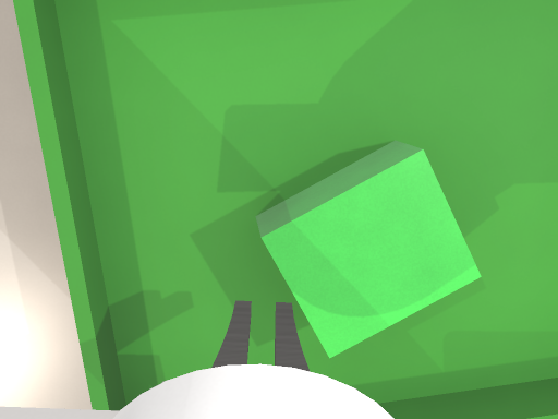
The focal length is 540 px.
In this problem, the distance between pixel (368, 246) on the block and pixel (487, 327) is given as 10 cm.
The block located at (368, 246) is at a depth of 22 cm.
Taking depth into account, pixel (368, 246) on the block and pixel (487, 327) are 10 cm apart.
